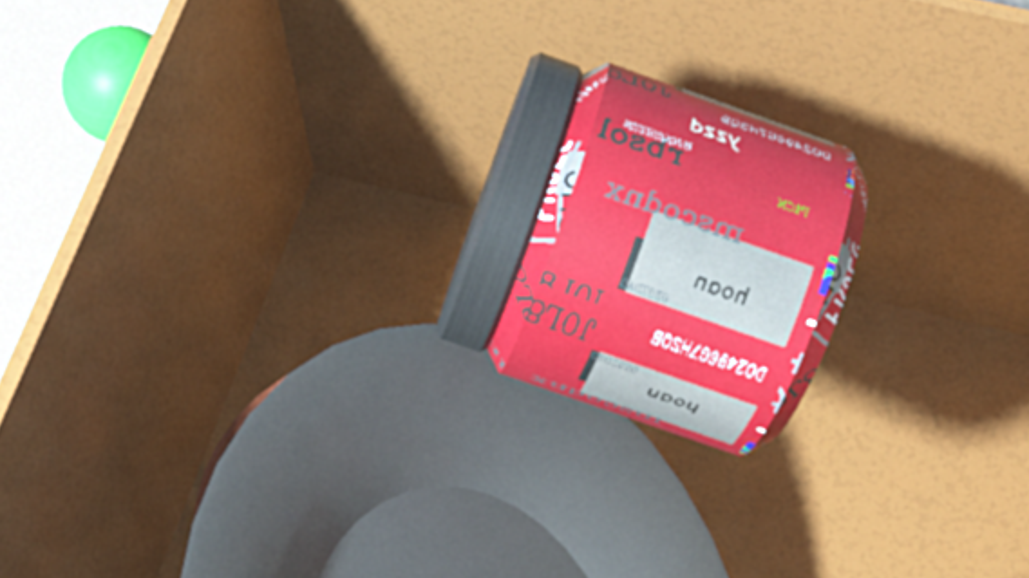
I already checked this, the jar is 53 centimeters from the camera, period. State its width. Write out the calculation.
Distance from the camera ≈ 53.0 cm (given)
Edge pixels: (481, 191), (836, 317)
Span in the image = √((836 − 481)² + (317 − 191)²) = 377 px
Focal length ≈ 2100 px
Real span = distance from the camera × span in the image ÷ focal length = 53.0 × 377 ÷ 2100 = 9.5 cm
